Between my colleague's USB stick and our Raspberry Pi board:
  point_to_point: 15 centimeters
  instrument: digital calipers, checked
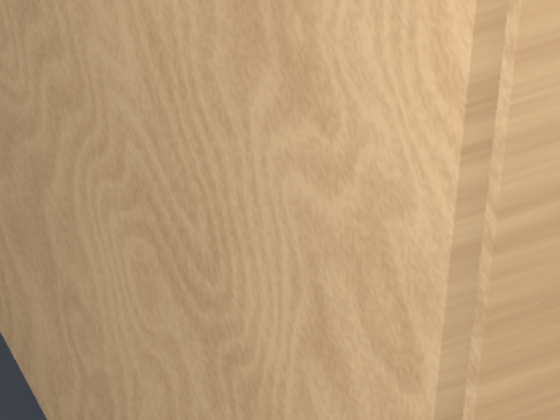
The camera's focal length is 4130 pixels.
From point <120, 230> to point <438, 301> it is 16 centimeters.
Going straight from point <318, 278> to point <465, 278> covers 6 centimeters.
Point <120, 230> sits 79 centimeters from the camera.
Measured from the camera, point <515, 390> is 65 centimeters away.
